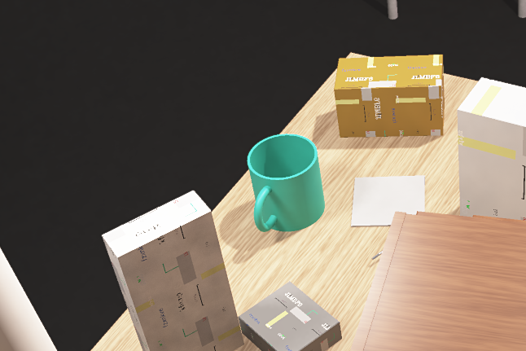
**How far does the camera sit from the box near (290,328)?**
Around 43.6 inches

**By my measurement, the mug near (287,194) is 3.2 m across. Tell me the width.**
I think there's been a mix-up: it looks like 3.2 inches, not 3.2 m.

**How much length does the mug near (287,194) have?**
Around 4.6 inches

